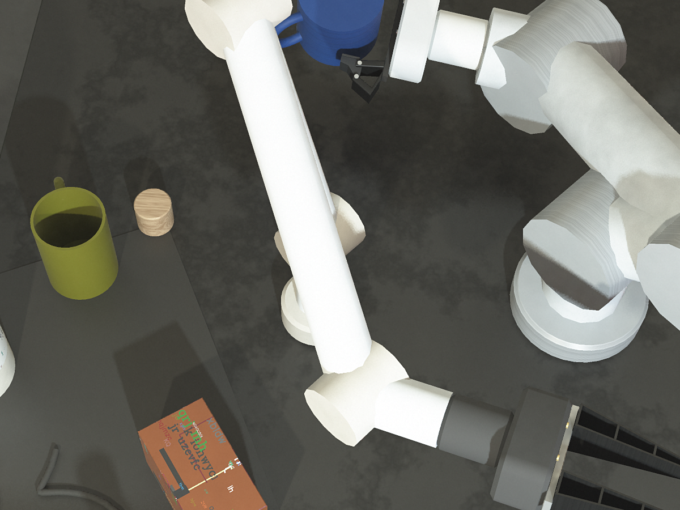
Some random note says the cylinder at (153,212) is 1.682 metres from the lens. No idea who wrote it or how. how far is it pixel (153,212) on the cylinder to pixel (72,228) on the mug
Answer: around 0.086 metres
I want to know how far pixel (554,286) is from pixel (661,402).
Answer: around 0.174 metres
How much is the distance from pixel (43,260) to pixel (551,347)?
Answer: around 0.513 metres
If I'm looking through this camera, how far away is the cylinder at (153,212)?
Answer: around 1.313 metres
